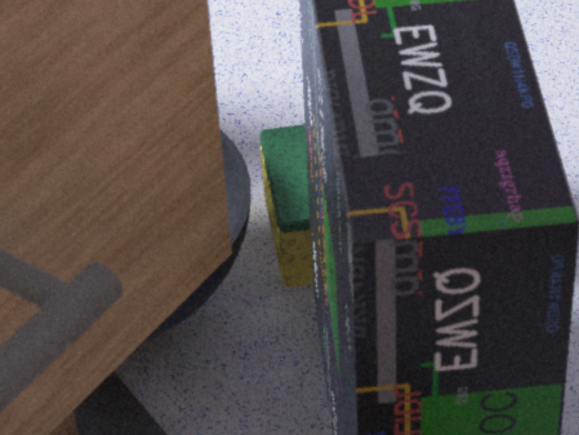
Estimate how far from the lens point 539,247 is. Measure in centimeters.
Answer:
50.9 centimeters.
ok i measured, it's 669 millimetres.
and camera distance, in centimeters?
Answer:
66.9 centimeters.
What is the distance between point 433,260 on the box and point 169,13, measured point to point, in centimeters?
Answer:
13.6 centimeters.
